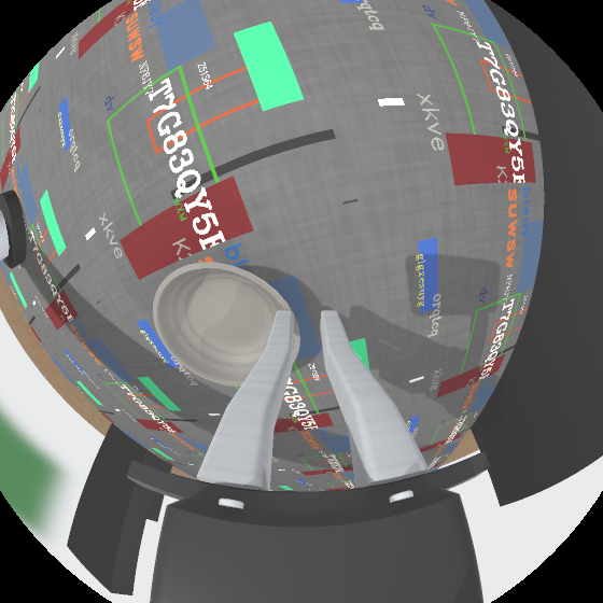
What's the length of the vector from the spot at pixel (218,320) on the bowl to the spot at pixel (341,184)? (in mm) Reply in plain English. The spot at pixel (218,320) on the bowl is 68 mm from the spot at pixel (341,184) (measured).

Straight line: 68 mm.

